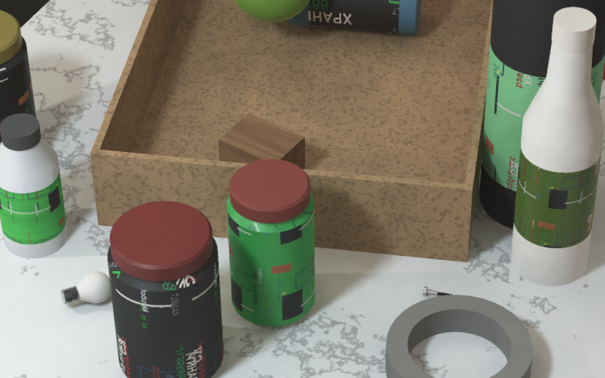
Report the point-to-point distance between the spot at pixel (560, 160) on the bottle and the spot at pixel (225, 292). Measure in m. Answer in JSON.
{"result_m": 0.28}

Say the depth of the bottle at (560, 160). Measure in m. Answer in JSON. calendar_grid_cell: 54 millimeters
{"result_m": 1.31}

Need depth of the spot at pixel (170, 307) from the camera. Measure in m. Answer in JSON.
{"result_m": 1.25}

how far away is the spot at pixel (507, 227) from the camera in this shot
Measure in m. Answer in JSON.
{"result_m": 1.45}

